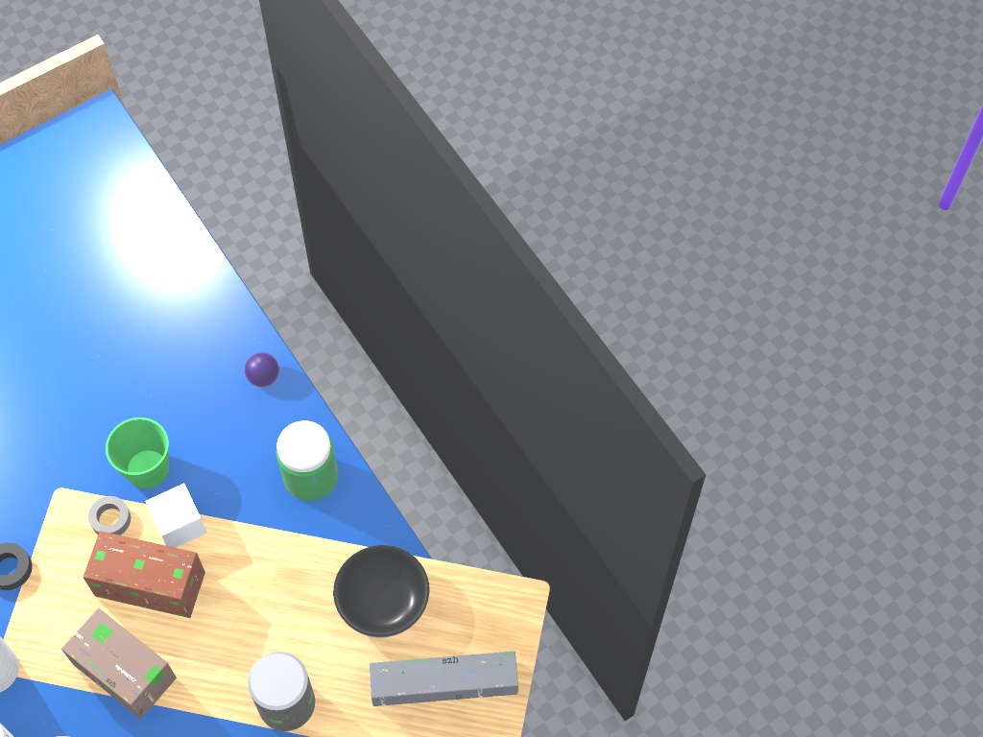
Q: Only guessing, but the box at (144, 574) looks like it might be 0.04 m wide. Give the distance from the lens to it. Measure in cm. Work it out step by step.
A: Physical span ≈ 9.0 cm
Edges: (136, 606), (151, 542)
Apparent span = sqrt((151 - 136)^2 + (606 - 542)^2) = 66 px
Focal length ≈ 1690 px
Distance from the camera = focal length * physical span / apparent span = 1690 * 9.0 / 66 = 230.5 cm
